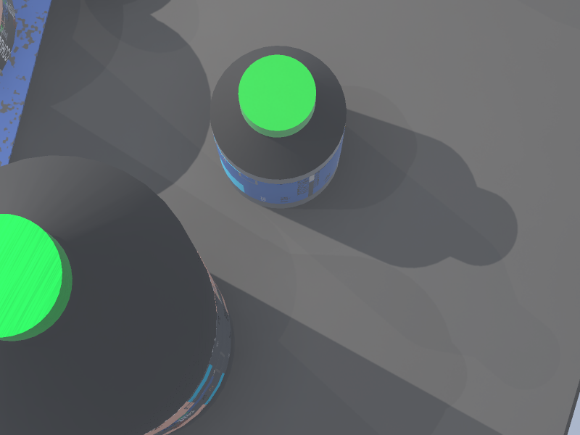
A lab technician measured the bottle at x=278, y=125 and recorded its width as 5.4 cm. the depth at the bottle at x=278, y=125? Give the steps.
True size = 5.4 cm, as given
Opposite edges: (211, 122), (343, 131)
Apparent size = √((343 - 211)² + (131 - 122)²) = 132 px
Focal length ≈ 1430 px
Depth = focal length × true size / apparent size = 1430 × 5.4 / 132 = 58.5 cm
